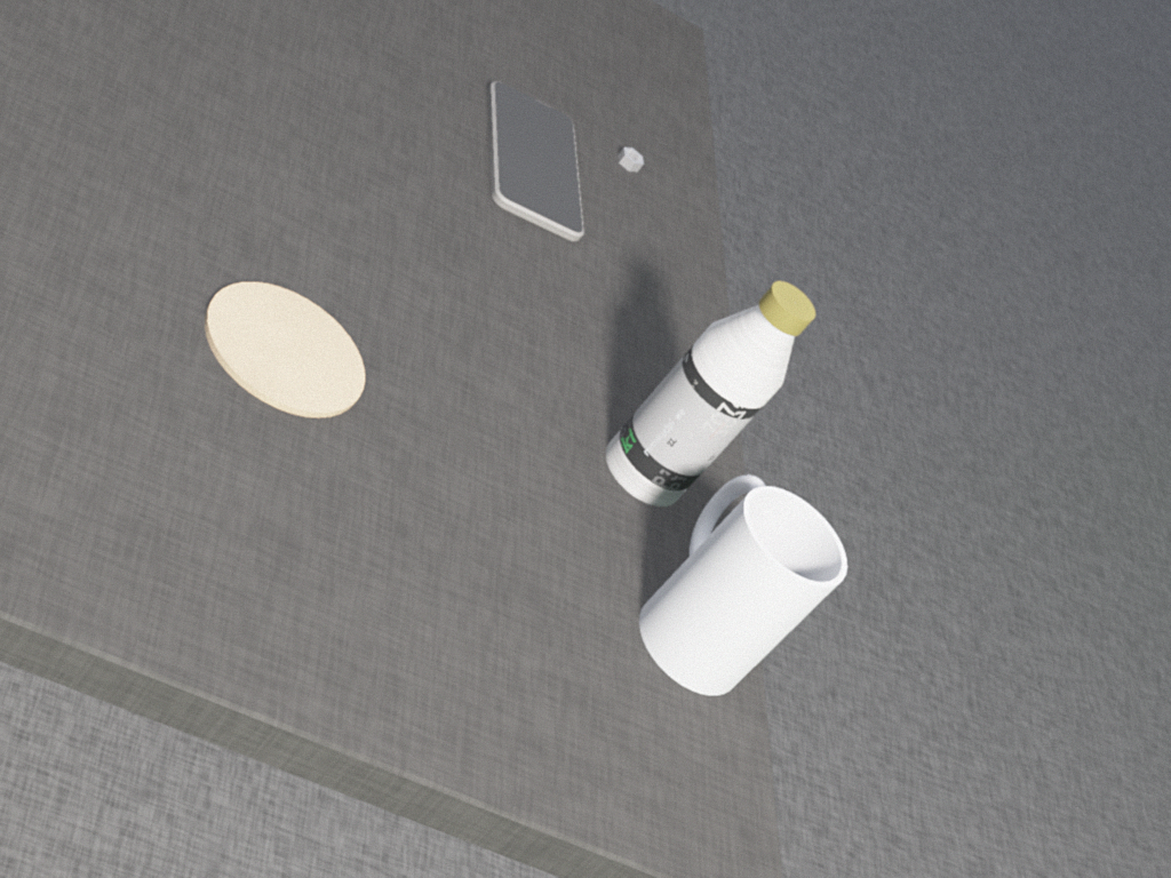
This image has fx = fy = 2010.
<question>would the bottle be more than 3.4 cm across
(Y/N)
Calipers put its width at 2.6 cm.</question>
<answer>N.</answer>
